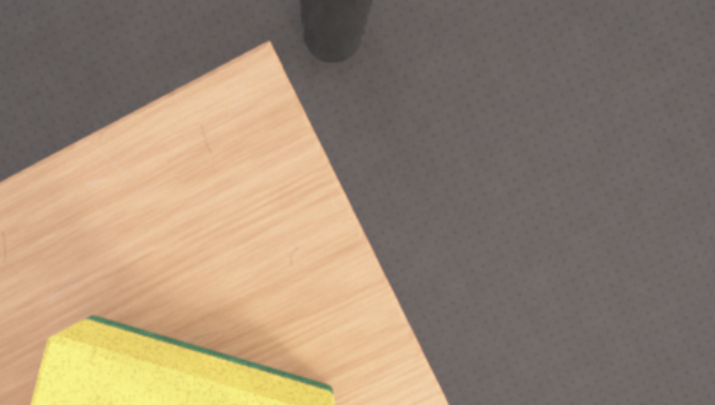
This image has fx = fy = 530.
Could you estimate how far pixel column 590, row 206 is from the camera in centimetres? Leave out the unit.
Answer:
84
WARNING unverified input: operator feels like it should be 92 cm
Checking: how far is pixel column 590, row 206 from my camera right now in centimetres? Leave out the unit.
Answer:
84
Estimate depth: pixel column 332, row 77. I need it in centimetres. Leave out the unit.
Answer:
81
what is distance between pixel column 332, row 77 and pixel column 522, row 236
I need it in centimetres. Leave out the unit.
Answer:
38
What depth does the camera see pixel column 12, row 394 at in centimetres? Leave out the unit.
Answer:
19
